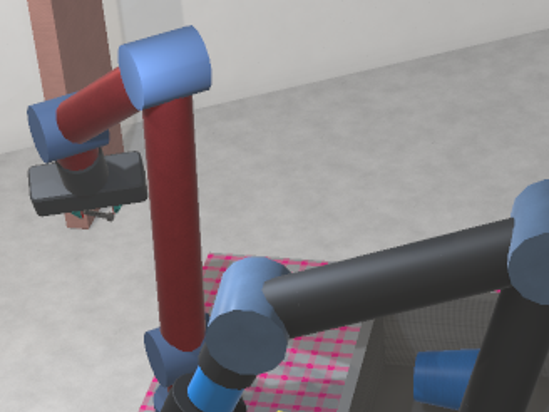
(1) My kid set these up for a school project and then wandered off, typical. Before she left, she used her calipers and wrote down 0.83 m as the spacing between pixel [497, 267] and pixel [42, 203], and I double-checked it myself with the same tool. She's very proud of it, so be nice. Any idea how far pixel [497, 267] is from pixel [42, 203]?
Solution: 0.83 m
